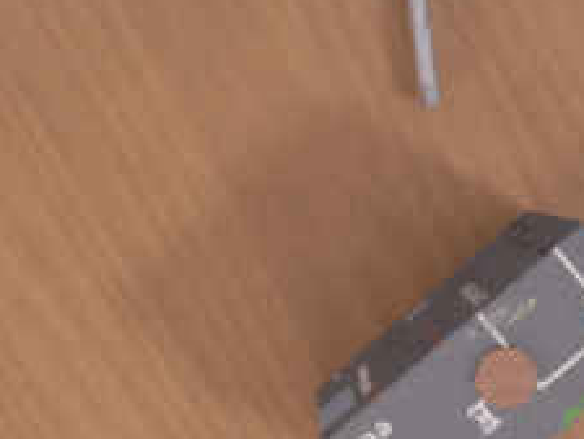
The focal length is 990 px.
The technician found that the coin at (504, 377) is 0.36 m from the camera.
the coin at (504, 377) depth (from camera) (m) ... 0.36
